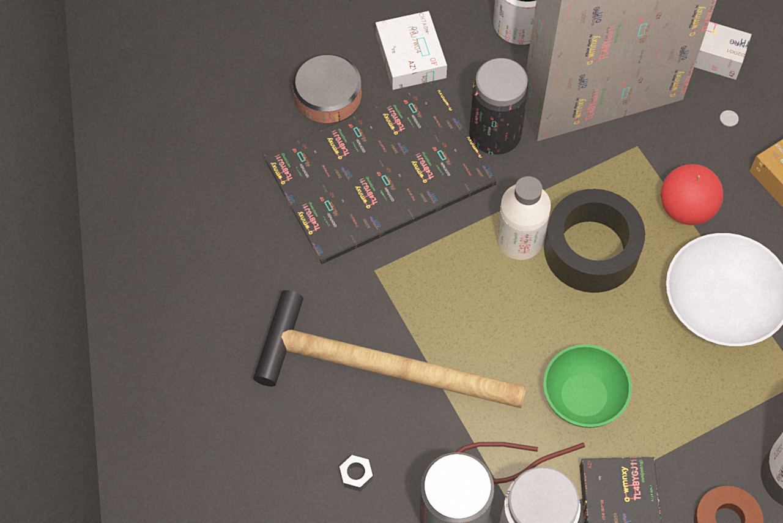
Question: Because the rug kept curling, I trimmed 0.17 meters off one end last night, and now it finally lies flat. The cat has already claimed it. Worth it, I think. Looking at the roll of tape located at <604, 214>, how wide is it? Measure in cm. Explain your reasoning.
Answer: Depth ≈ 158.2 cm
Edges: (547, 229), (640, 252)
Size in the image = sqrt((640 - 547)^2 + (252 - 229)^2) = 96 px
Focal length ≈ 1370 px
Actual size = depth * size in the image / focal length = 158.2 * 96 / 1370 = 11.1 cm
